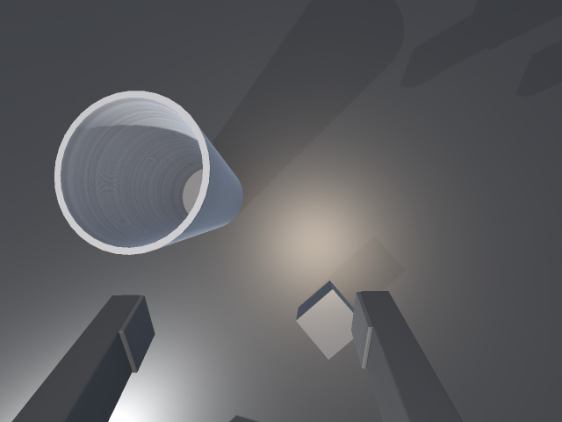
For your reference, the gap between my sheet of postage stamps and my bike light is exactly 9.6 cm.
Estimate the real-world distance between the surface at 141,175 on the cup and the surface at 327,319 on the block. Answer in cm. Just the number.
14.8
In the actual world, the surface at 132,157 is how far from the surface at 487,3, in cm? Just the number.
27.4
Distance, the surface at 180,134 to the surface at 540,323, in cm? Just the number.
26.8
